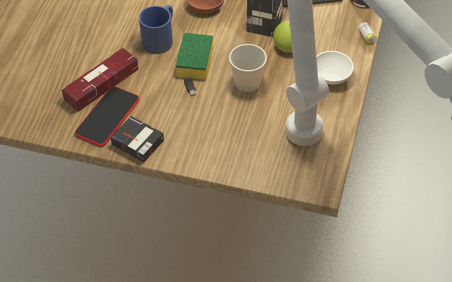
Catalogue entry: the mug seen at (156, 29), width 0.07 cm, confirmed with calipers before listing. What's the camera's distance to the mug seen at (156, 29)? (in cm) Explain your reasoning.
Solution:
0.07 cm can't be right, so I'll go by the picture.
Physical span ≈ 7.1 cm
Endpoints: (140, 31), (171, 28)
Apparent span = √((171 - 140)² + (31 - 28)²) = 31 px
Focal length ≈ 910 px
Depth = focal length × physical span / apparent span = 910 × 7.1 / 31 = 208.4 cm
